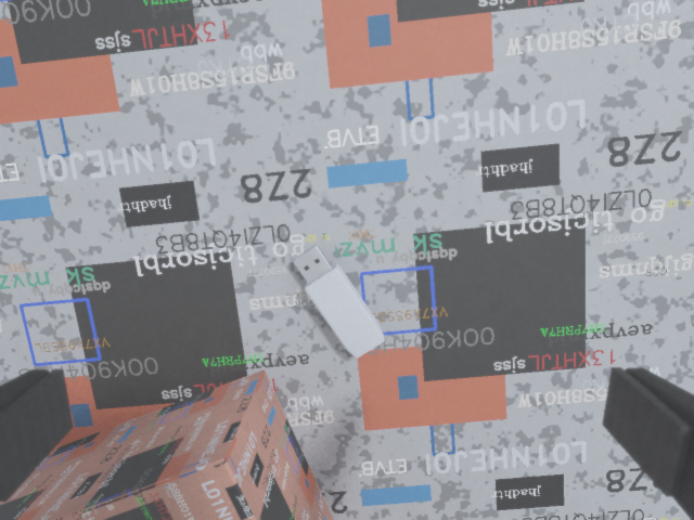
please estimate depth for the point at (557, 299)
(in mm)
206 millimeters

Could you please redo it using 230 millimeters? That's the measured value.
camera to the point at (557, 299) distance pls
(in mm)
230 millimeters

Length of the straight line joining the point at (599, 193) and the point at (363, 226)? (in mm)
110 millimeters

